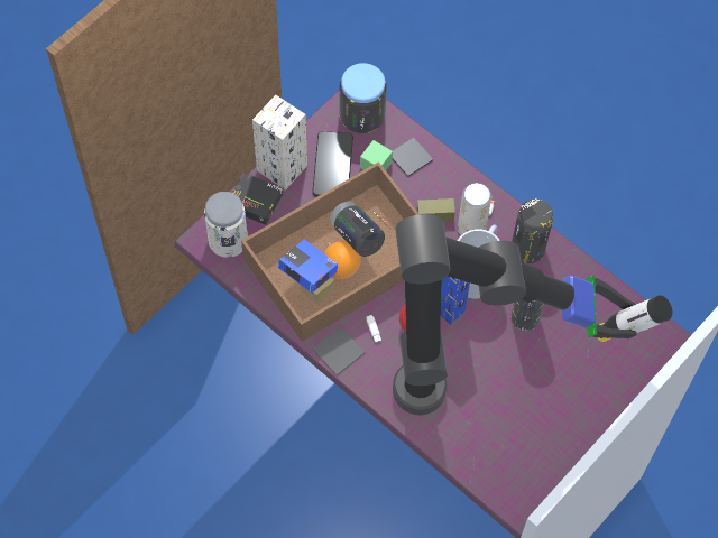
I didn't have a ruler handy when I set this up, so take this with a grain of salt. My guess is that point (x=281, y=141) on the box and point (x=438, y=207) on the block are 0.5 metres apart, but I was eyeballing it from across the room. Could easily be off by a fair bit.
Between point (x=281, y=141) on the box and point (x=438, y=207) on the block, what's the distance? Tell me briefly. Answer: About 0.33 metres.
